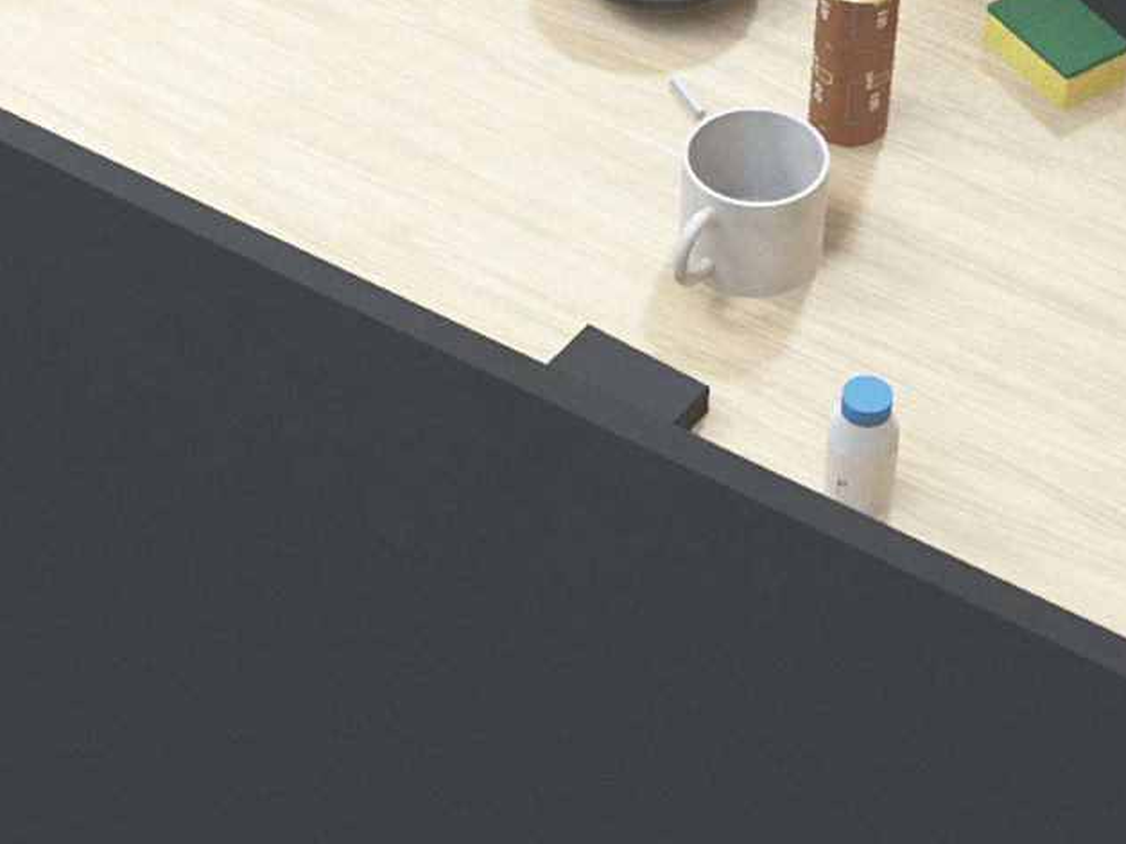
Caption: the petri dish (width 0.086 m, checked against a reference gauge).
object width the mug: 0.1 m
